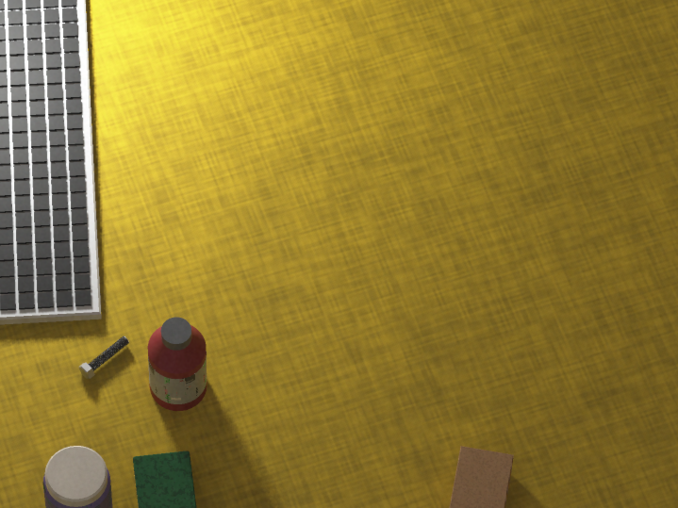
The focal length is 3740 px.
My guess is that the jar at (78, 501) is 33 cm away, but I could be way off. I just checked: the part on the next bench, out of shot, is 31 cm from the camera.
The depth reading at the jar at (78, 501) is 354 cm.
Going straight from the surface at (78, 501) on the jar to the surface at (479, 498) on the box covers 40 cm.
